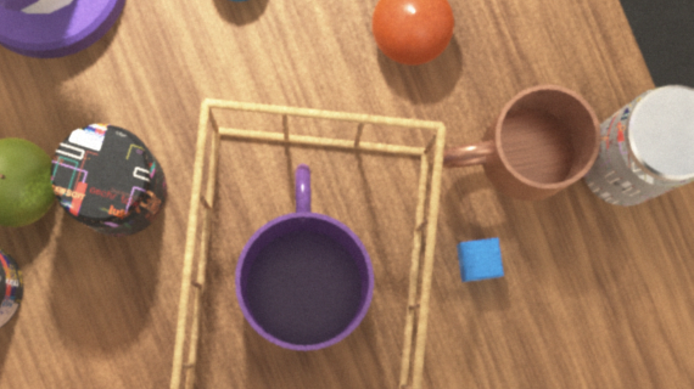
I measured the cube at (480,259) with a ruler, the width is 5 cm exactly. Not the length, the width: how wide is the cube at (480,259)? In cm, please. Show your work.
Real size = 5.0 cm (given)
So the width is 5.0 cm.
